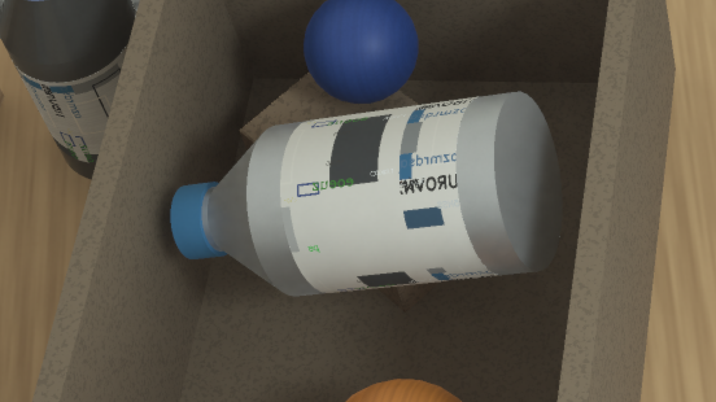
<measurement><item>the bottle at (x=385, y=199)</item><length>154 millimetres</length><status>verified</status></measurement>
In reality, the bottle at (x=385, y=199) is 66 millimetres wide.
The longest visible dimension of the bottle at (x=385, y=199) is 154 millimetres.
